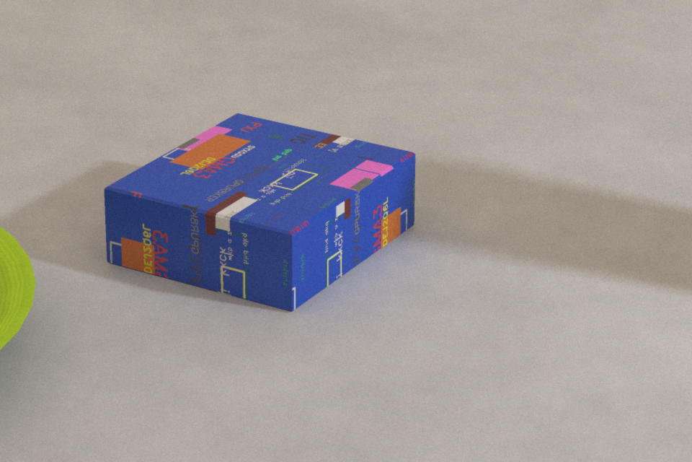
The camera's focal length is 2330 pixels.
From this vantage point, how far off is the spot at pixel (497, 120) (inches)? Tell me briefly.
Around 34.3 in.

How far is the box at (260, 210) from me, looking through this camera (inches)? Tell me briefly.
Depth: 28.6 in.

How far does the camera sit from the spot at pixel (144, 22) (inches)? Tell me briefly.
Its depth is about 38.4 in.

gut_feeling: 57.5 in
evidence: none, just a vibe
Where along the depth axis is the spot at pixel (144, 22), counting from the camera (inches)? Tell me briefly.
38.4 in, roughly.

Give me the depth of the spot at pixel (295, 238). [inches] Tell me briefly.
Looks like 28.1 in.

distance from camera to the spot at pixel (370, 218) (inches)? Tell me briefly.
Looks like 29.6 in.

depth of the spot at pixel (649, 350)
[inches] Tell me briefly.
Maybe 27.5 in.

